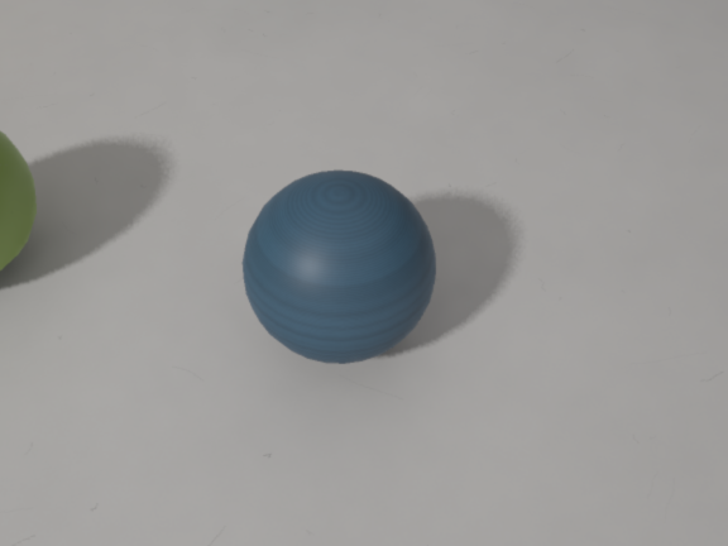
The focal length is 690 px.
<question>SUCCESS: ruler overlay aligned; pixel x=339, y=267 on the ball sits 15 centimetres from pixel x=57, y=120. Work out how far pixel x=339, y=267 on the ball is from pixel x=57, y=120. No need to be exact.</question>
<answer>15 centimetres</answer>
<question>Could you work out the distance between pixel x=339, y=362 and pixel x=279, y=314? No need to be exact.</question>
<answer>approximately 2 centimetres</answer>
